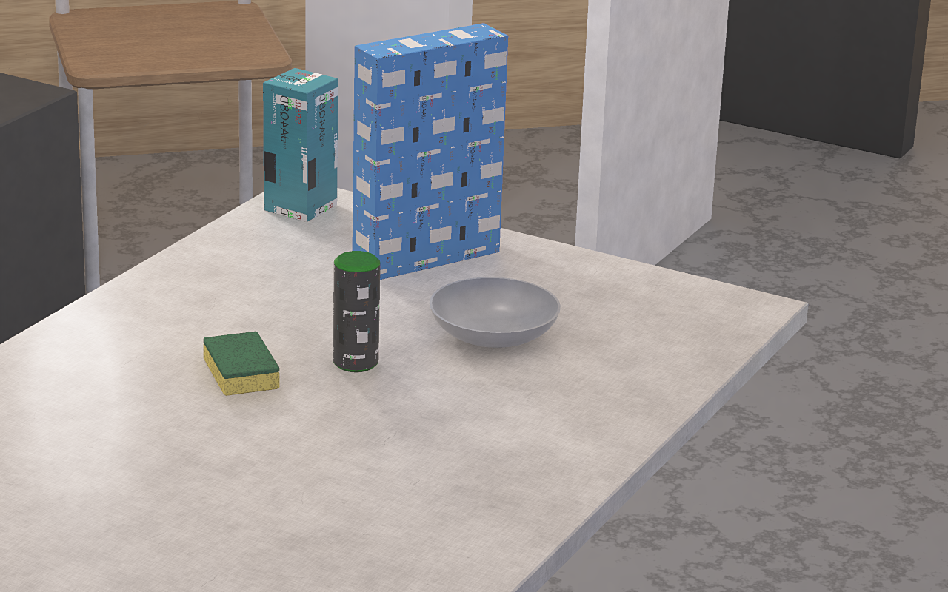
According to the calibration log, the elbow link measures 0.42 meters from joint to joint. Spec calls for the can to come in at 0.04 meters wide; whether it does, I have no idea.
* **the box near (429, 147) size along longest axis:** 0.3 meters.
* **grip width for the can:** 0.05 meters.
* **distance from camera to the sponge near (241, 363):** 2.65 meters.
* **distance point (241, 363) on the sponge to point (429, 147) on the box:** 0.42 meters.
